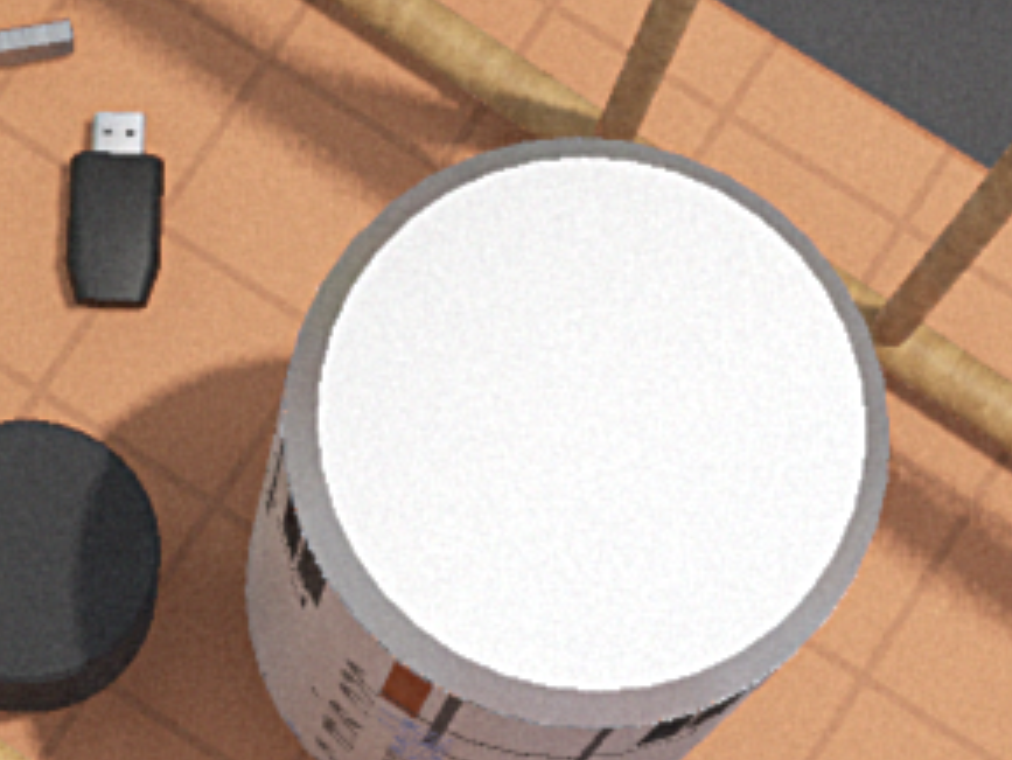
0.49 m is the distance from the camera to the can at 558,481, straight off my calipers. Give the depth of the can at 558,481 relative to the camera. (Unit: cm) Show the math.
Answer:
Distance from the camera: about 49.0 cm (your figure)
Answer: 49.0 cm
